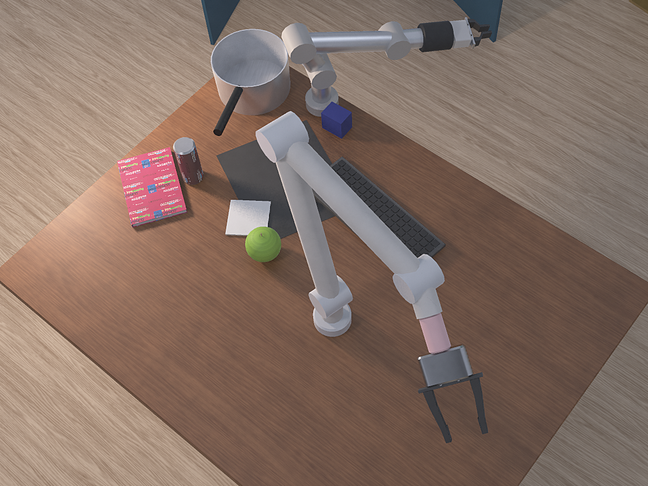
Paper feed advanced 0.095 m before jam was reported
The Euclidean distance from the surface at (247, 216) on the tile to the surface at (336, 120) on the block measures 0.3 m.
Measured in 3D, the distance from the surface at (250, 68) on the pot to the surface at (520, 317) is 1 m.
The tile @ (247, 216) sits 2.1 m from the camera.
